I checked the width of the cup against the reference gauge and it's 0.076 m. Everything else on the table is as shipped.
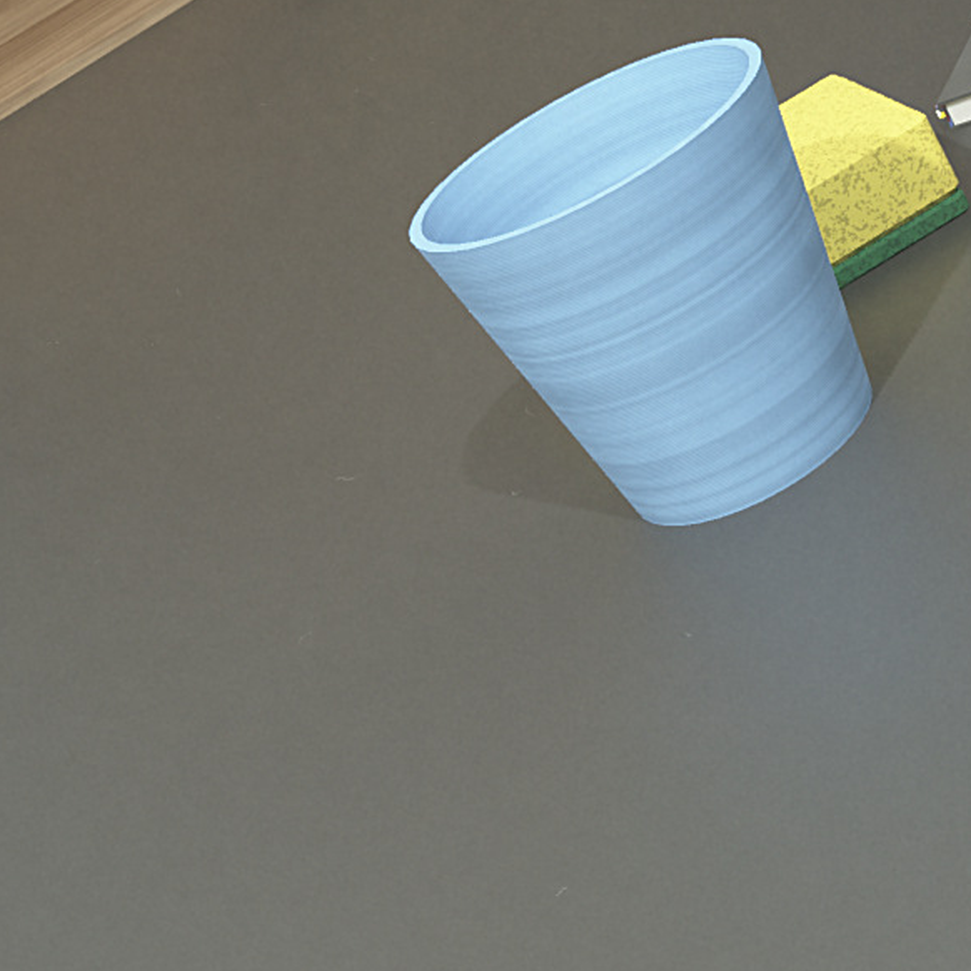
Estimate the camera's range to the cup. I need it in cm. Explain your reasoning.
True size = 7.6 cm (from the question)
Edge pixels: (520, 369), (817, 221)
Size in the image = √((817 - 520)² + (369 - 221)²) = 332 px
Focal length ≈ 2640 px
Distance = focal length · true size / size in the image = 2640 · 7.6 / 332 = 60.4 cm
